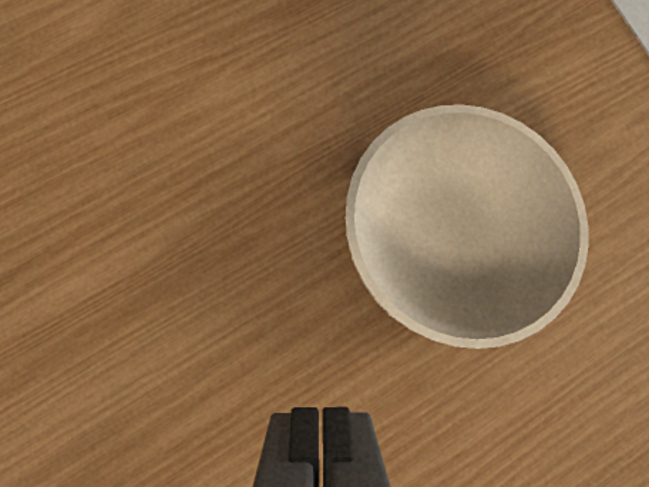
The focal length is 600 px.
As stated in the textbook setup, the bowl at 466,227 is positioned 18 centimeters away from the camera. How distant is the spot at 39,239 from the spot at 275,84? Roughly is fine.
8 centimeters
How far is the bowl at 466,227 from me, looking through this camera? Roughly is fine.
18 centimeters
